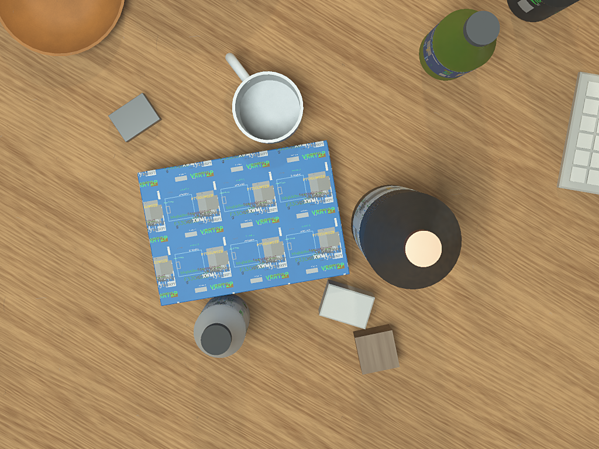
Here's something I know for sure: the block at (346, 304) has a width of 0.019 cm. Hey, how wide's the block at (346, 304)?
I think there's been a mix-up: it looks like 5.5 cm, not 0.019 cm.
